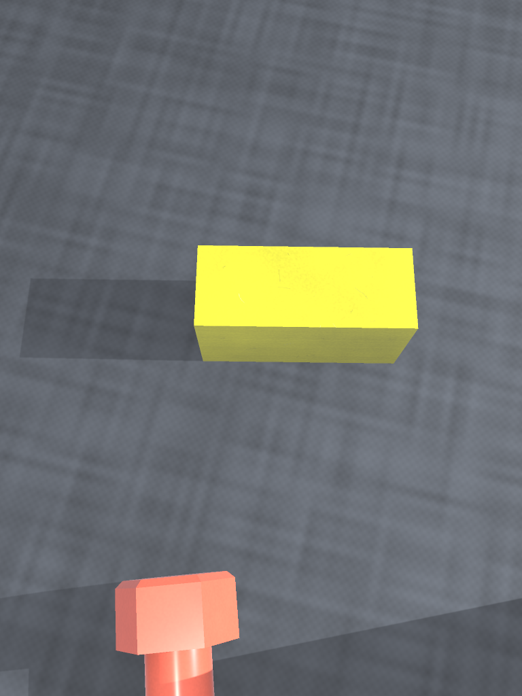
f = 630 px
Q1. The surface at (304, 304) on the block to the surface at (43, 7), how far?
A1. About 197mm.

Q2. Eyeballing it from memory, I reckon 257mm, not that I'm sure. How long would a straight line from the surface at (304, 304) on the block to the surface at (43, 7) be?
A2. About 197mm.

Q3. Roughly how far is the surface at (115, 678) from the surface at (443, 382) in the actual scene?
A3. About 146mm.

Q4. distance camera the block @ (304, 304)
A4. About 196mm.

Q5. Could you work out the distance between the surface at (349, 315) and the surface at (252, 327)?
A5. About 30mm.

